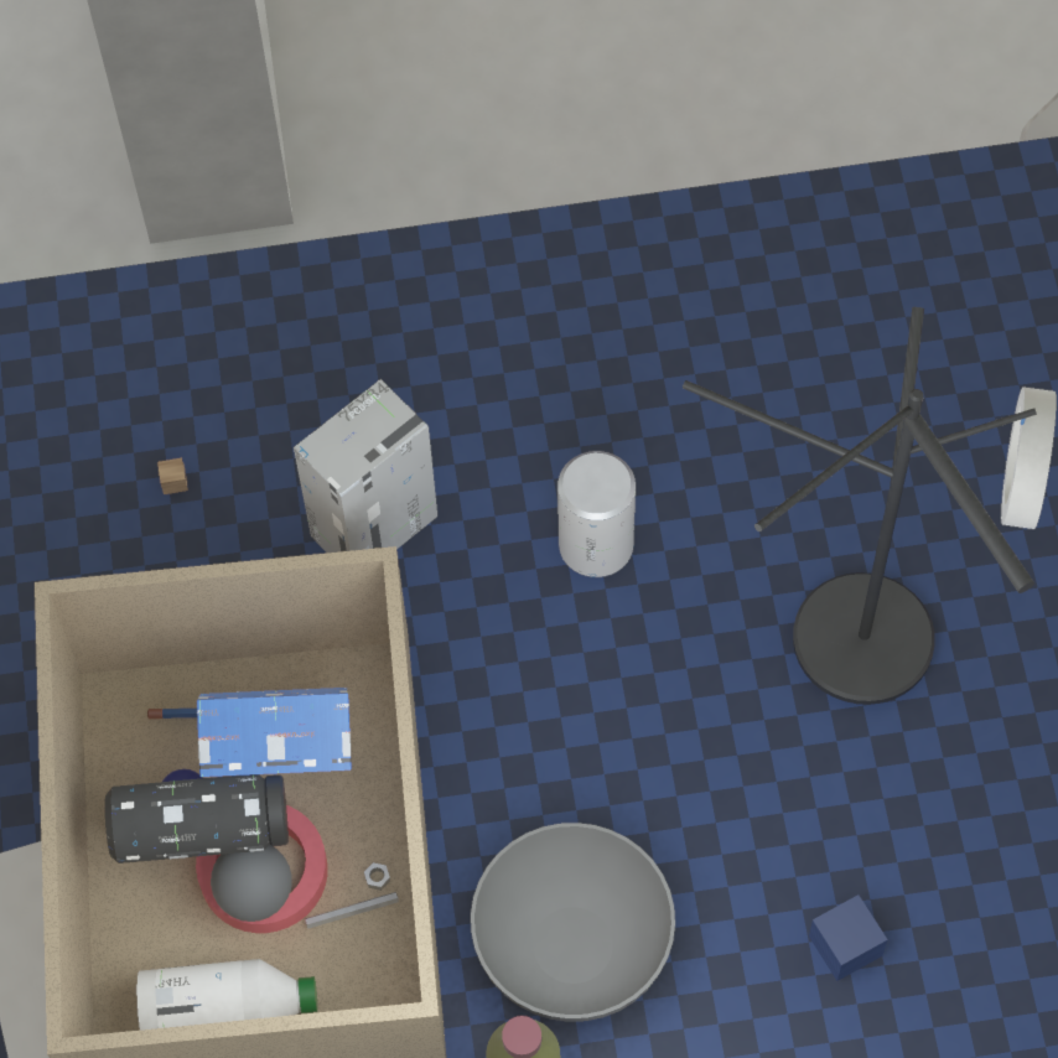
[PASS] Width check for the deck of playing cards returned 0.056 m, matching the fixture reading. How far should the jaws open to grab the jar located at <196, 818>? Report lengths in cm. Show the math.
Distance from the camera ≈ 227.6 cm
Edges: (192, 779), (199, 855)
Size in the image = √((199 - 192)² + (855 - 779)²) = 76 px
Focal length ≈ 2820 px
Real size = distance from the camera × size in the image / focal length = 227.6 × 76 / 2820 = 6.1 cm
